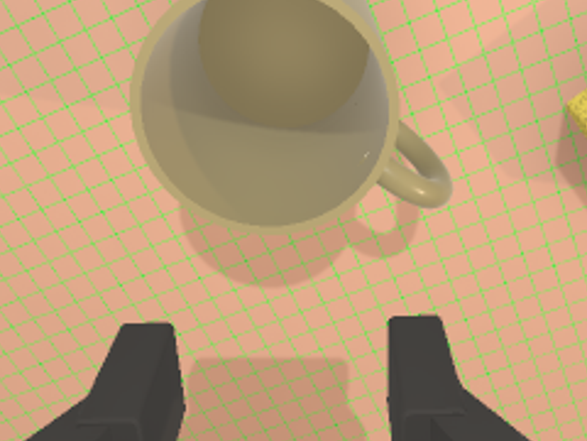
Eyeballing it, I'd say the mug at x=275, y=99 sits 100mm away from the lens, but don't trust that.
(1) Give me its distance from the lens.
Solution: The camera is separated from the mug at x=275, y=99 by 287mm.
